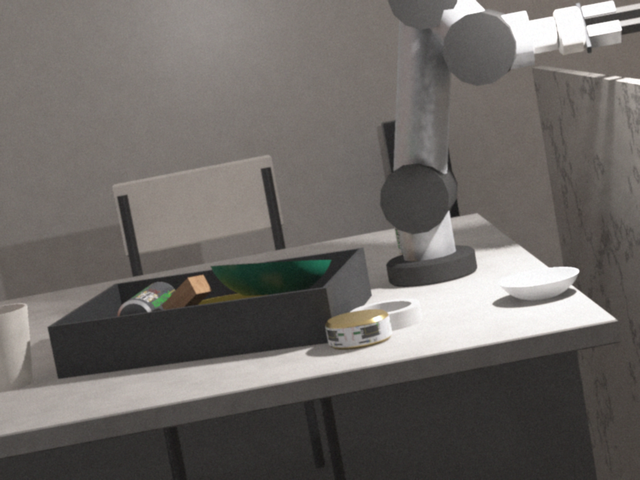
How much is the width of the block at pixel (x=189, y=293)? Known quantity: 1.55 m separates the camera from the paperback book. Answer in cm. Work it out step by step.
Distance from the camera ≈ 228.1 cm
Edge pixels: (178, 287), (195, 304)
Size in pixels = sqrt((195 - 178)^2 + (304 - 287)^2) = 24 px
Focal length ≈ 1630 px
Physical size = distance from the camera * size in pixels / focal length = 228.1 * 24 / 1630 = 3.4 cm
